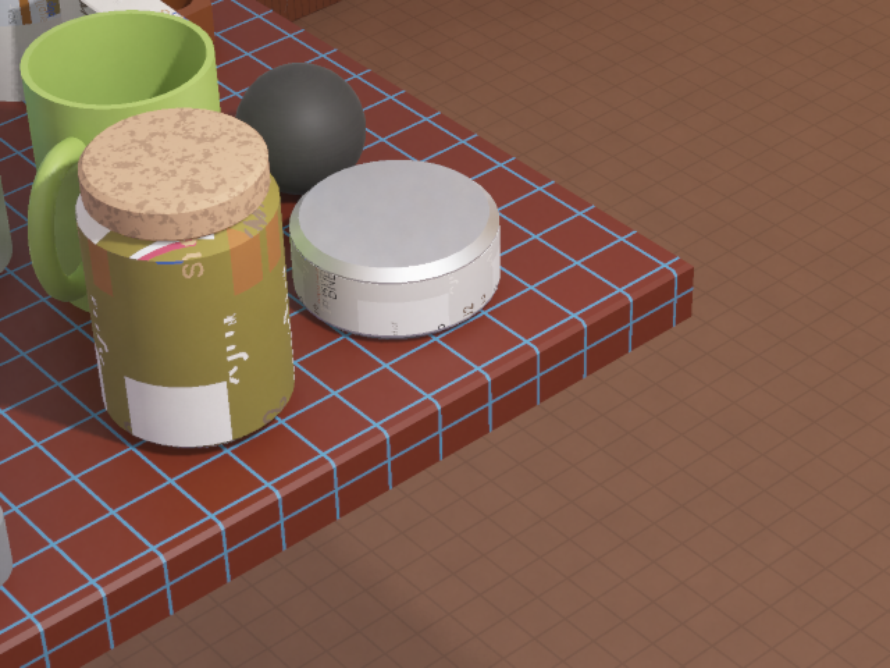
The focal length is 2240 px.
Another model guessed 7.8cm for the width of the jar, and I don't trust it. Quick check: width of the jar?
roughly 7.1cm
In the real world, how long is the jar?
roughly 12.6cm
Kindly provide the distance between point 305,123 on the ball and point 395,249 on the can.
roughly 8.8cm
